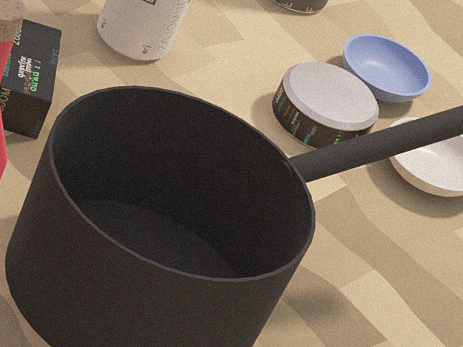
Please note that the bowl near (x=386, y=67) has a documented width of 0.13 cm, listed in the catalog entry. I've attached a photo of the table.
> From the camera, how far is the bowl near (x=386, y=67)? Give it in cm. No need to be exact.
Somewhere near 195 cm.
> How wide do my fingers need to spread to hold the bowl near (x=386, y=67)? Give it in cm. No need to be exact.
It looks closer to 8 cm, so I'd double-check that 0.13 cm.
